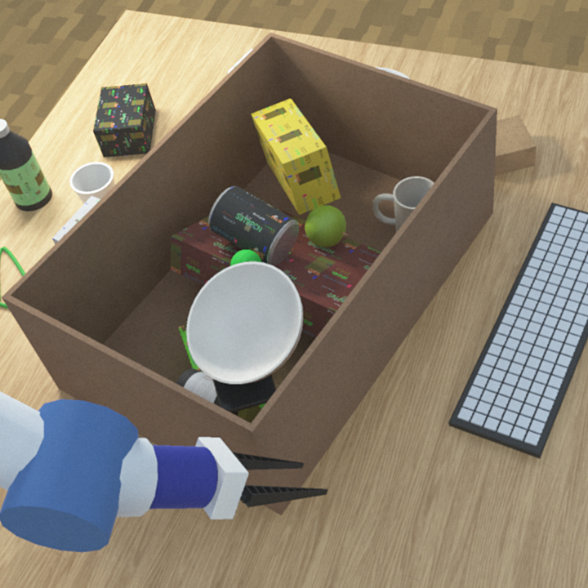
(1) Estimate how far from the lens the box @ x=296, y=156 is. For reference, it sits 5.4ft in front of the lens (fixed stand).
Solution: 5.4ft.
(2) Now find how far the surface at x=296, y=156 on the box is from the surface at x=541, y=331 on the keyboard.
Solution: 1.7ft.
